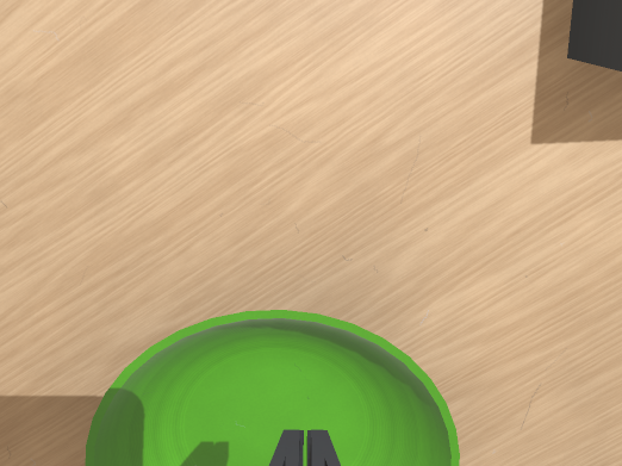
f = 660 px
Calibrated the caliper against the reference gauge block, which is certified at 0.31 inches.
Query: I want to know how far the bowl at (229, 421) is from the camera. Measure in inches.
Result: about 10 inches
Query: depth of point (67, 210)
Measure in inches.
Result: about 9 inches
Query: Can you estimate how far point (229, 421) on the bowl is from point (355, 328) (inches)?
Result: about 3 inches
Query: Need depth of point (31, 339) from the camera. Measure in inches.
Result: about 9.6 inches
